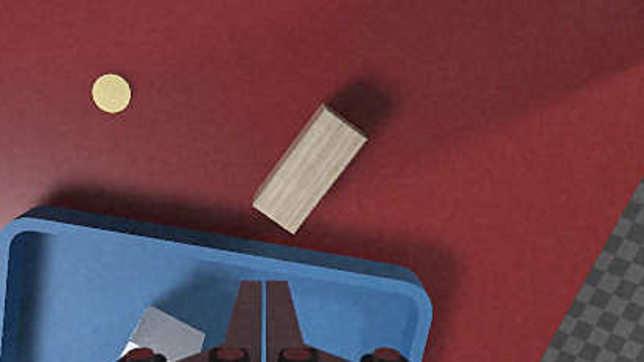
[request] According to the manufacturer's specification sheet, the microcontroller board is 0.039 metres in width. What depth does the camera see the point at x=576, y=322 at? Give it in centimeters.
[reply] 129.8
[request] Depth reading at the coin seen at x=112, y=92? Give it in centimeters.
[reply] 33.9
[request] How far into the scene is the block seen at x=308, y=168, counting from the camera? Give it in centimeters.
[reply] 32.9
